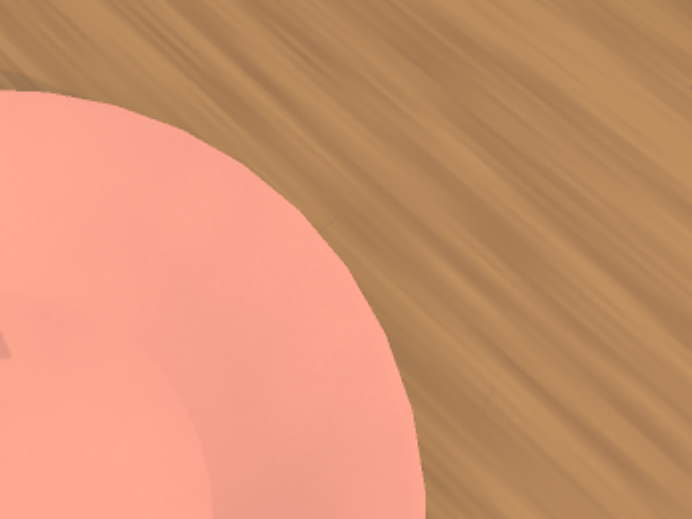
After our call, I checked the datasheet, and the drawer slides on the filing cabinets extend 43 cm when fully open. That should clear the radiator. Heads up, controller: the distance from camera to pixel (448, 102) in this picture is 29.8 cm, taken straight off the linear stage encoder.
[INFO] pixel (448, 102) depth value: 29.8 cm.
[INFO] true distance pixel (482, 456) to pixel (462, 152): 8.4 cm.
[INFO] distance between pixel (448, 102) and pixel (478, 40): 2.3 cm.
